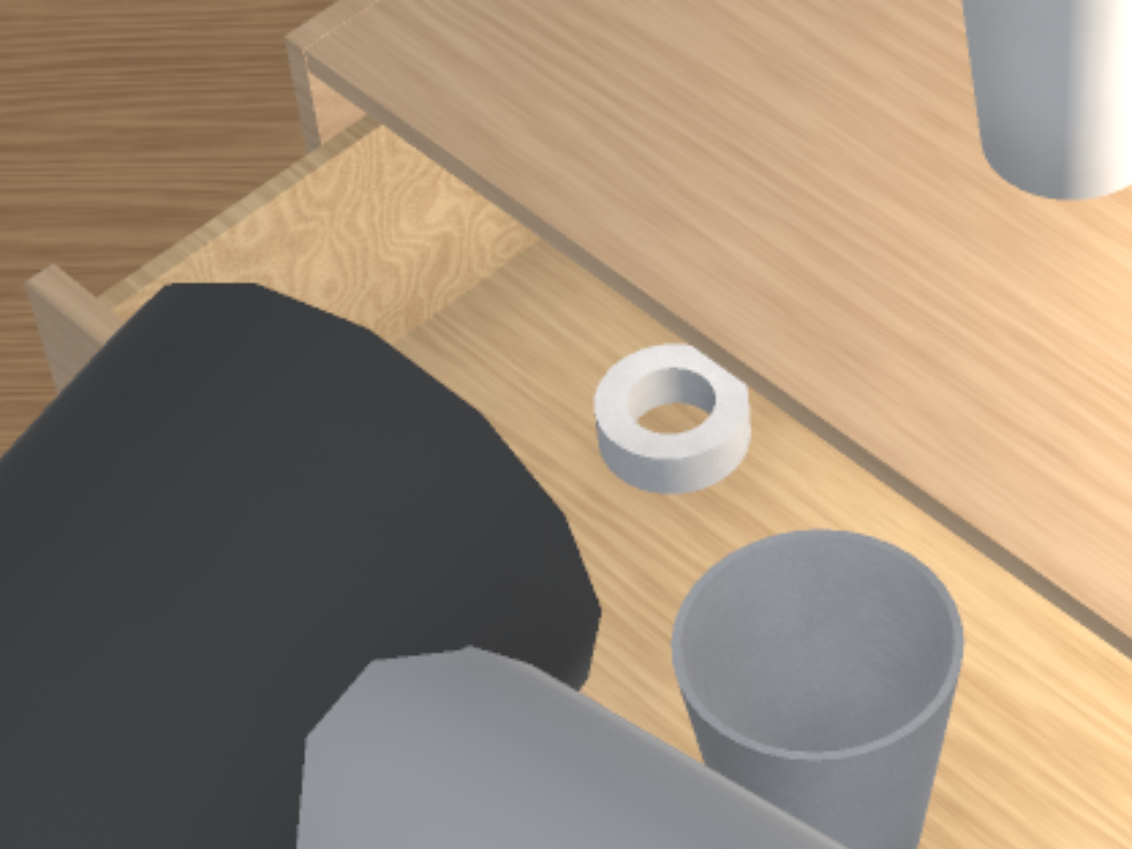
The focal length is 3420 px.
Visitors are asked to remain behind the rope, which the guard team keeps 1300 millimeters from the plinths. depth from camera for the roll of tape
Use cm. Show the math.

Real size ≈ 5.4 cm
Opposite edges: (596, 427), (748, 410)
Size in pixels = √((748 − 596)² + (427 − 410)²) = 153 px
Distance from the camera = focal length × real size ÷ size in pixels = 3420 × 5.4 ÷ 153 = 120.7 cm
